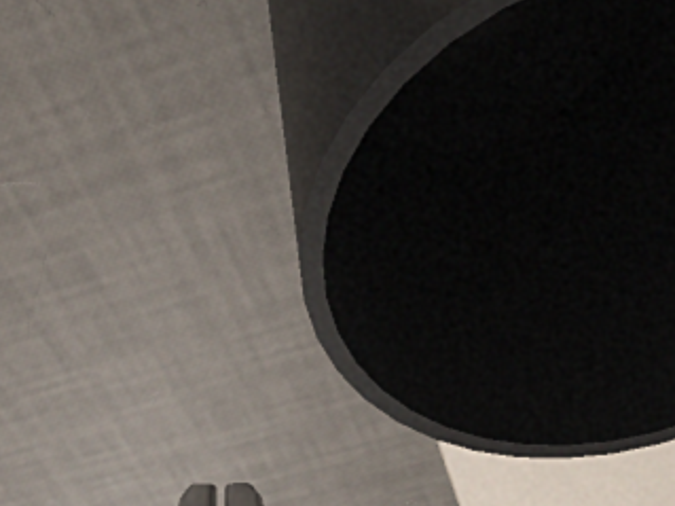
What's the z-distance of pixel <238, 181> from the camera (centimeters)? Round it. It's roughly 21 cm from the lens.
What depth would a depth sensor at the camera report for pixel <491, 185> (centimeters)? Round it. 20 cm.
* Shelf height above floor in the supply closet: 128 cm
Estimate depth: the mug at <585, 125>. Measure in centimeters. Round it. Its depth is about 20 cm.
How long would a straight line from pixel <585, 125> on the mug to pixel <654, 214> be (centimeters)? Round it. roughly 4 cm
